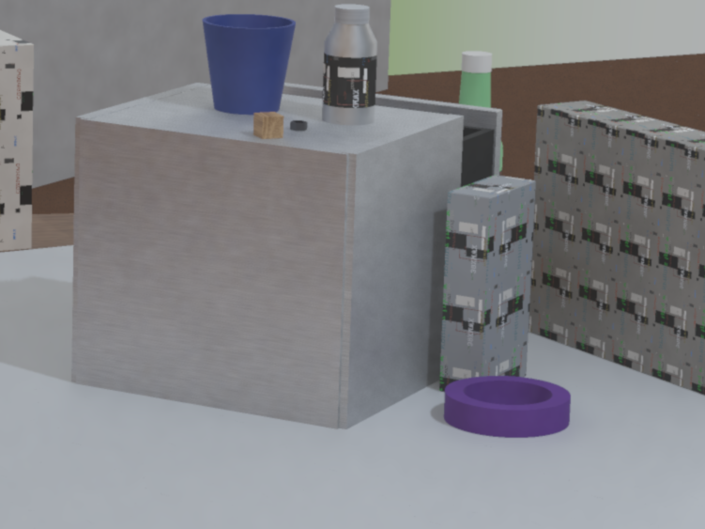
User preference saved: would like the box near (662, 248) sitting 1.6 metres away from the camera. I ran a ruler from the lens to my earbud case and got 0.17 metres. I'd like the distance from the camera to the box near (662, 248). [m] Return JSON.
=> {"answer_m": 2.74}
